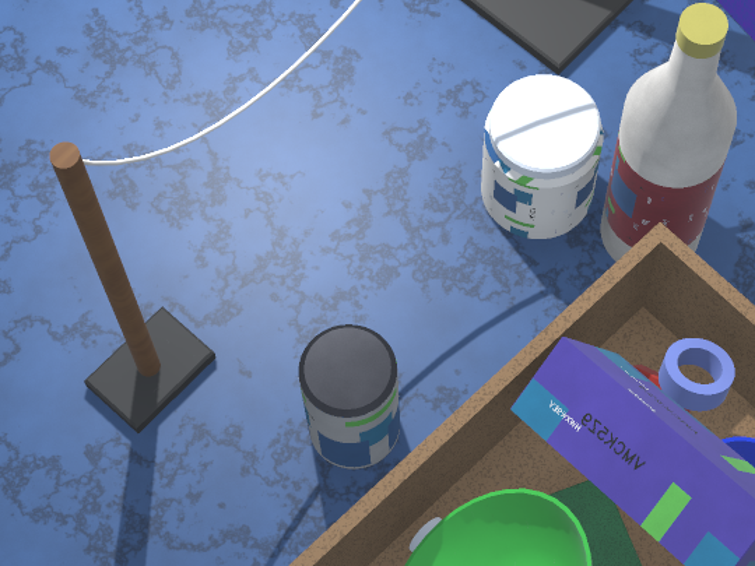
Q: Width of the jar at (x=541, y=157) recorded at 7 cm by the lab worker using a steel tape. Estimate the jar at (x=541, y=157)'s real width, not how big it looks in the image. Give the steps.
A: Physical size = 7.0 cm (as stated)
Answer: 7.0 cm
